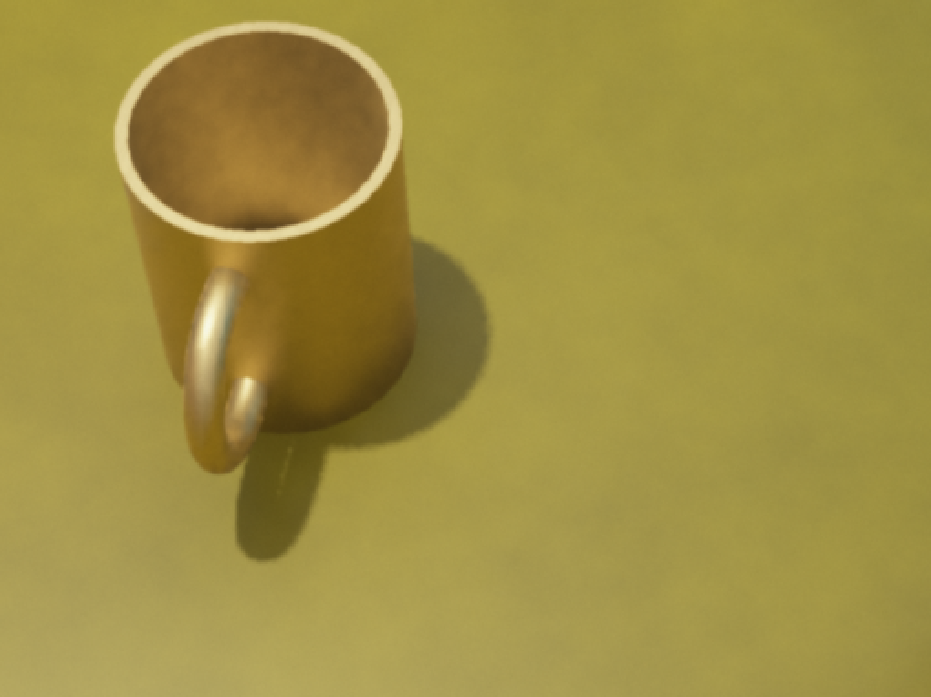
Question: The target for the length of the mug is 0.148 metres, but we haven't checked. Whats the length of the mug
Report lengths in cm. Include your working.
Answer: Depth: about 58.4 cm
Edge pixels: (232, 26), (330, 425)
Apparent size = sqrt((330 - 232)^2 + (425 - 26)^2) = 411 px
Focal length: about 2250 px
Real size = depth * apparent size / focal length = 58.4 * 411 / 2250 = 10.7 cm
